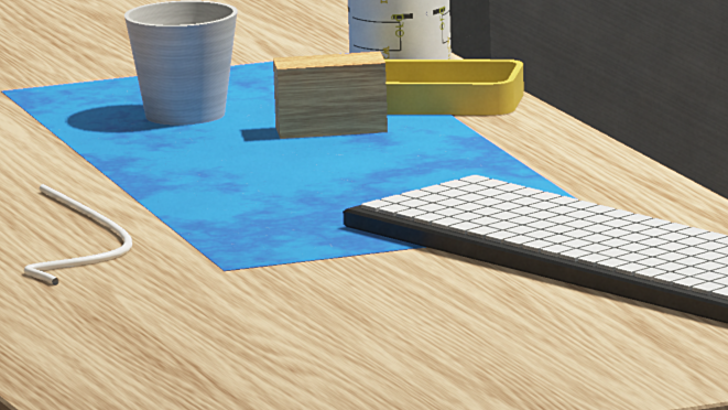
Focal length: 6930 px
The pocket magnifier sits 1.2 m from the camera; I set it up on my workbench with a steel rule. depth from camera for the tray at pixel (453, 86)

5.3 m

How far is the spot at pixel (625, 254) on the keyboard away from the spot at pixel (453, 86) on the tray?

0.51 m

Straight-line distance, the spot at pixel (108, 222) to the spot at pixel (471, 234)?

0.28 m

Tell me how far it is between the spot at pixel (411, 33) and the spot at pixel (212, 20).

0.16 m

